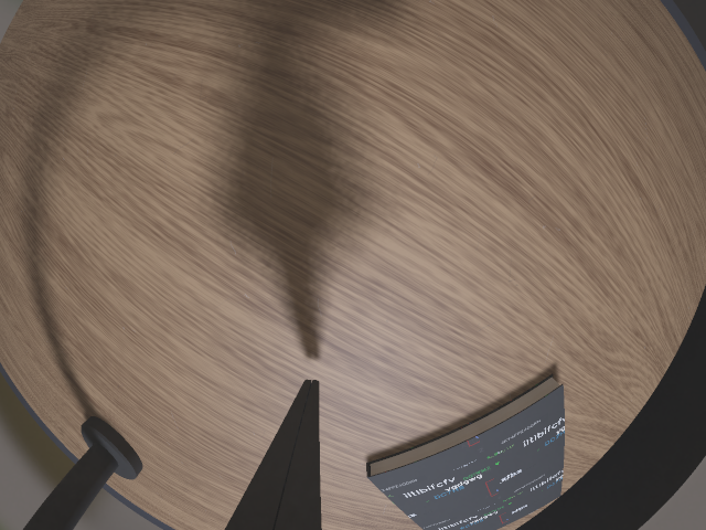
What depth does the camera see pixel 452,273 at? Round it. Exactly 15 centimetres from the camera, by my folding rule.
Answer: 15 centimetres
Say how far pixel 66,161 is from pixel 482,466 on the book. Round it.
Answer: roughly 43 centimetres
